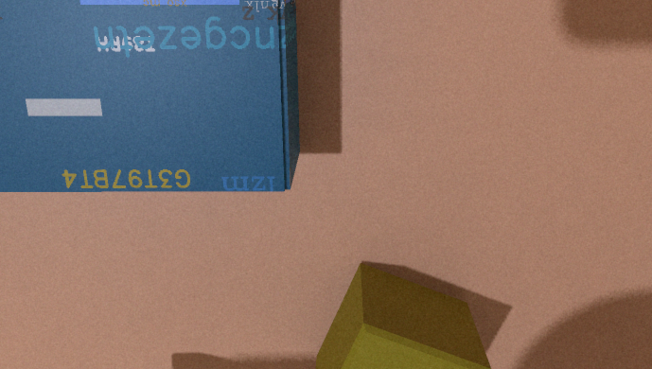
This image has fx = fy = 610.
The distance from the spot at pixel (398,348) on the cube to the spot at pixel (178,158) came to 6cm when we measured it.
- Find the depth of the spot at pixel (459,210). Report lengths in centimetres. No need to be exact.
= 15
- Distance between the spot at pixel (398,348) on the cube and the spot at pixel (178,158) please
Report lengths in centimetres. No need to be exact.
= 6
